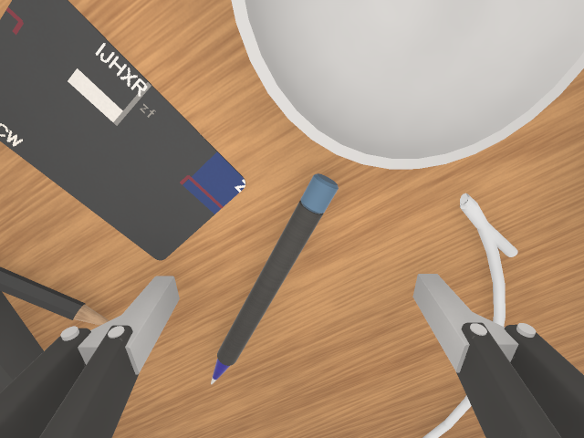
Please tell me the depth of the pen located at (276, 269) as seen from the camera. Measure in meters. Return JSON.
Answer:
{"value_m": 0.114}
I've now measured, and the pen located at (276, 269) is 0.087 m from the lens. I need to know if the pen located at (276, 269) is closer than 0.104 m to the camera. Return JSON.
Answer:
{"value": true}
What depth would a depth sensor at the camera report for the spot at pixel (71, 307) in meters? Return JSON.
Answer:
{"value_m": 0.095}
